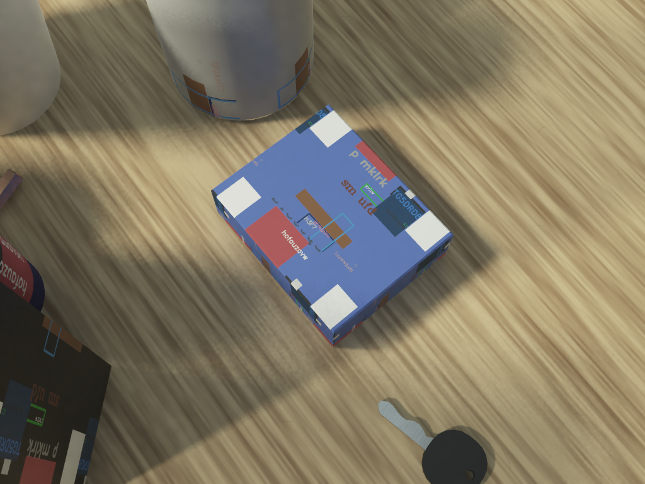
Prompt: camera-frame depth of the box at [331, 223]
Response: Close to 33.5 cm.

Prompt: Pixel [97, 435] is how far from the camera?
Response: Close to 33 cm.

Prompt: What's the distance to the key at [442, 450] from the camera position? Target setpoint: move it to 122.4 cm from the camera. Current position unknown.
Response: That's 32.5 cm.

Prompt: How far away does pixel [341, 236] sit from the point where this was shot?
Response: I'd say 33.3 cm.

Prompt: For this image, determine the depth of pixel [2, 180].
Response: 36.3 cm, roughly.

